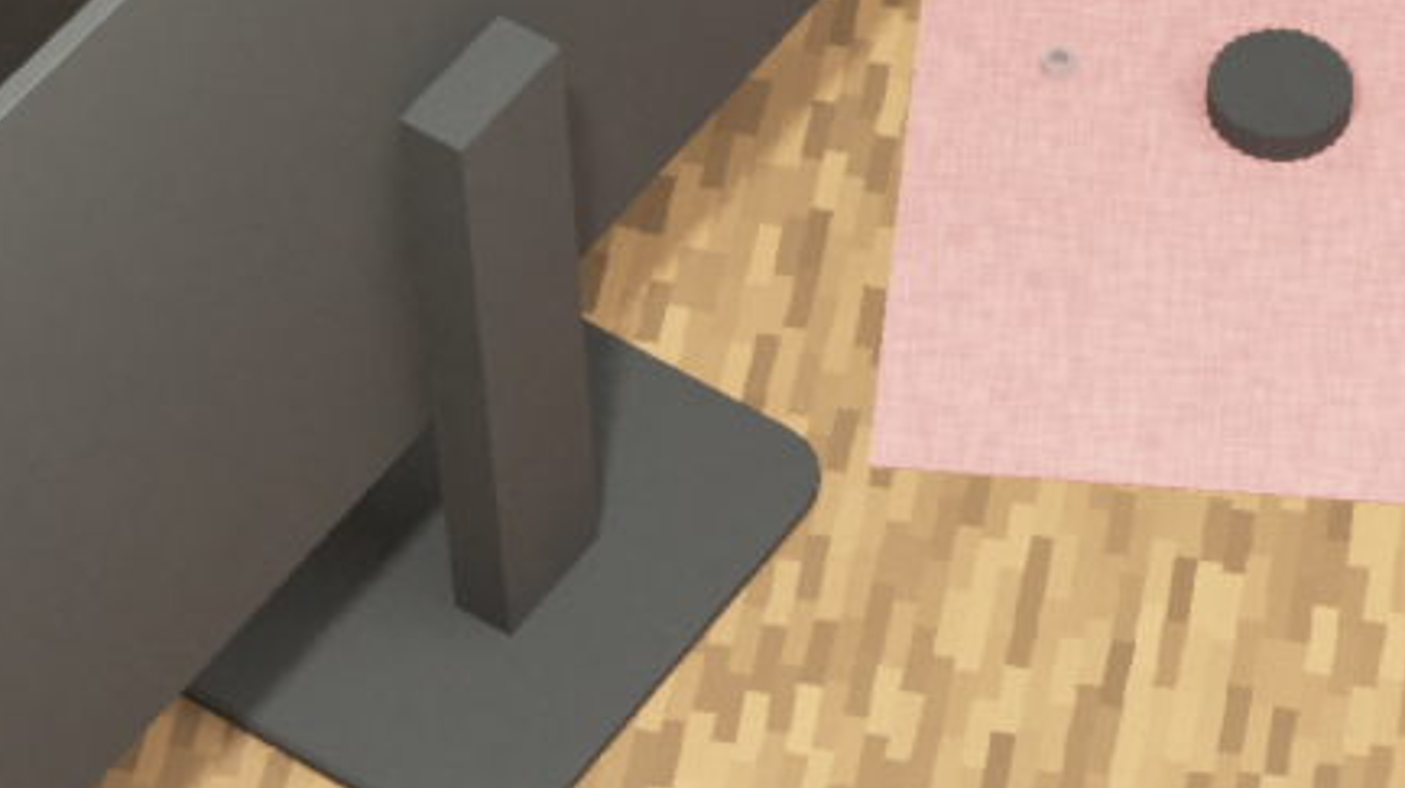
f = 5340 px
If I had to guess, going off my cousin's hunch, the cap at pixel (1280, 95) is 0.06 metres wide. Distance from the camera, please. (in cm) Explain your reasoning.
True size: about 5.7 cm
Edge pixels: (1208, 94), (1351, 94)
Size in pixels = 1351 - 1208 = 143 px
Distance = focal length * true size / size in pixels = 5340 * 5.7 / 143 = 212.9 cm
